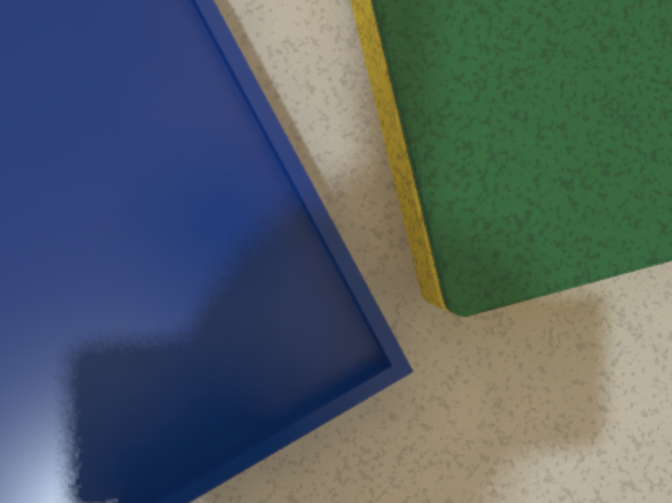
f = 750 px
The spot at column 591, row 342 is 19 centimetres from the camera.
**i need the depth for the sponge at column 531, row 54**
Approximately 15.8 centimetres

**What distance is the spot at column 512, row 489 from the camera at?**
Approximately 18.9 centimetres

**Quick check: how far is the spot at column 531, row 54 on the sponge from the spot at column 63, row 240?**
Approximately 11 centimetres

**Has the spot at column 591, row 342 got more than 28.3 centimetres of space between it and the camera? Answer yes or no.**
No

